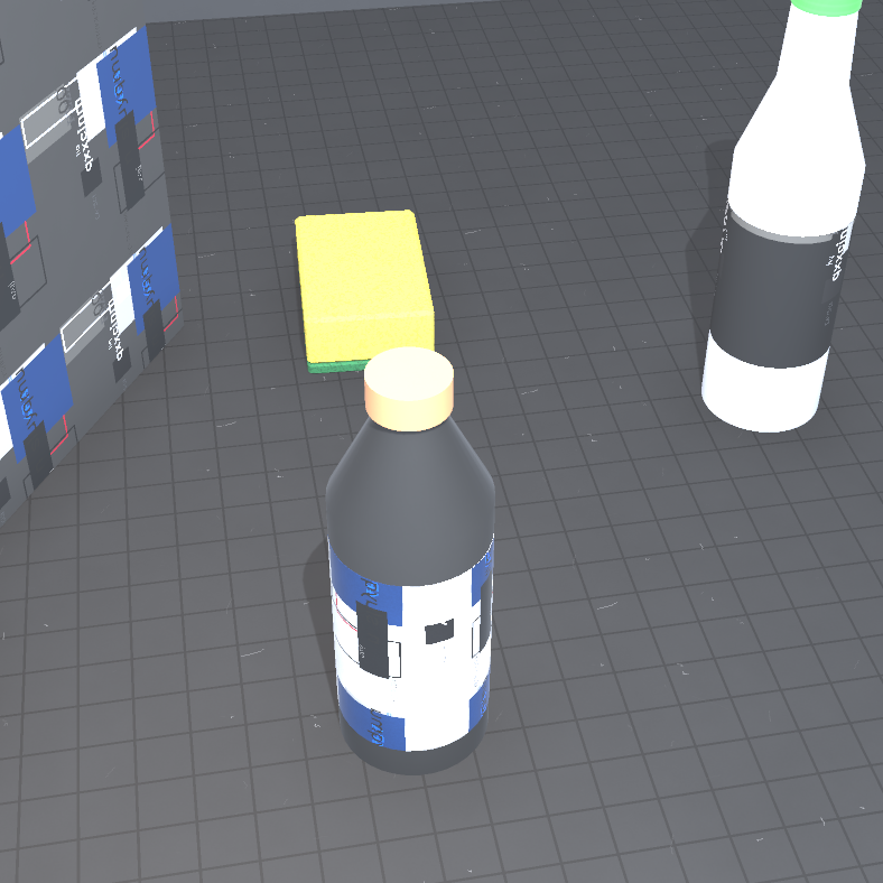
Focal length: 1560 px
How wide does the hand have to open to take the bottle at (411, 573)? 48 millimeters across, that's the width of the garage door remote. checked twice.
58 millimeters
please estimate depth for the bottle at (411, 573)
539 millimeters
